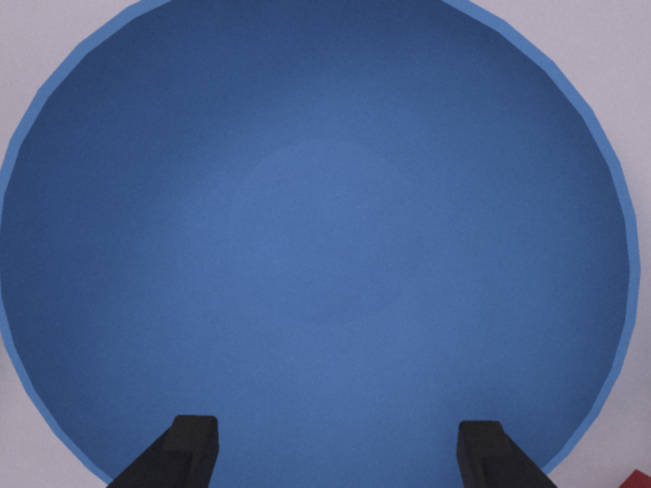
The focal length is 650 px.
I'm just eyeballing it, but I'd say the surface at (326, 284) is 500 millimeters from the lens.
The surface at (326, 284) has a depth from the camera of 253 millimeters.
